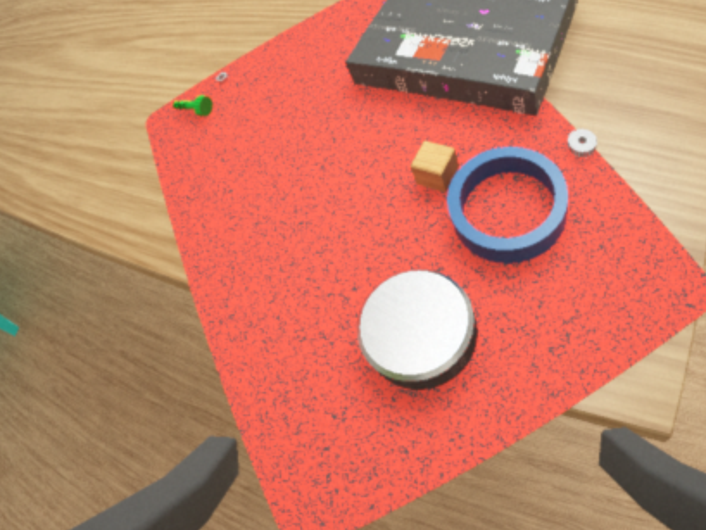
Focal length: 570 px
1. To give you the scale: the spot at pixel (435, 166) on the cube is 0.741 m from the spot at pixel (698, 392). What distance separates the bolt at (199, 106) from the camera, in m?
0.448 m.
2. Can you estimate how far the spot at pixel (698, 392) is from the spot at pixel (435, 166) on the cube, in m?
0.741 m.
